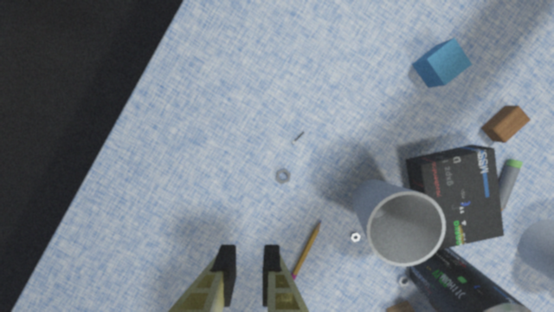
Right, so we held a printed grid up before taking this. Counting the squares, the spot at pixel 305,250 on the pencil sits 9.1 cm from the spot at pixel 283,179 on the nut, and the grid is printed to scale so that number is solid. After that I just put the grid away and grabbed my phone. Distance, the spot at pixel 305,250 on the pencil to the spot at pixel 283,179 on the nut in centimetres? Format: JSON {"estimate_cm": 9.1}
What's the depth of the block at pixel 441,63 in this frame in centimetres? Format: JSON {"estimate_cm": 28.8}
